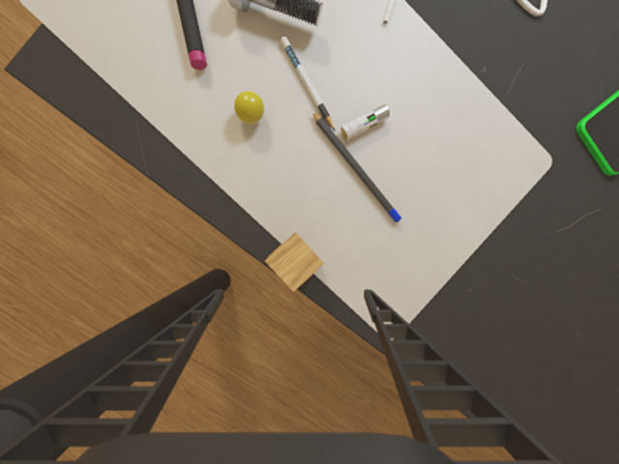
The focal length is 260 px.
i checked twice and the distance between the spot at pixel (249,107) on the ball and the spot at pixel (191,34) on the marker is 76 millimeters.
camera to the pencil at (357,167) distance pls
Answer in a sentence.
The depth is 221 millimeters.
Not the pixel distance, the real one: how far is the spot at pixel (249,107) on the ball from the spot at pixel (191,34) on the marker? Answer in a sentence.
It comes to 76 millimeters.
